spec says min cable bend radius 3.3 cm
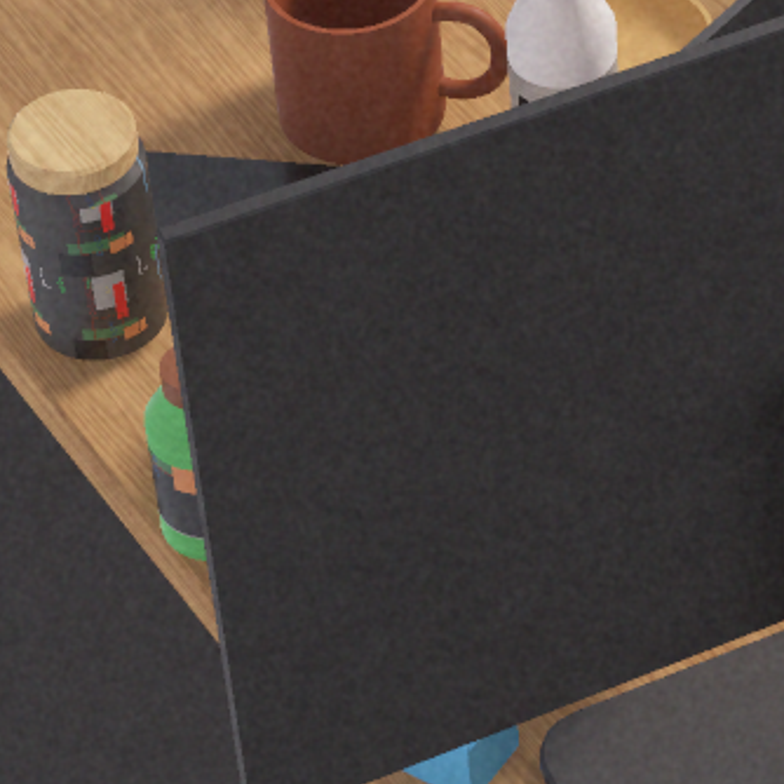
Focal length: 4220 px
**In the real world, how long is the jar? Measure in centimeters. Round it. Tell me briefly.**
around 13 cm

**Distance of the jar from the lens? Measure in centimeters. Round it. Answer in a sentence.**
Its depth is about 191 cm.

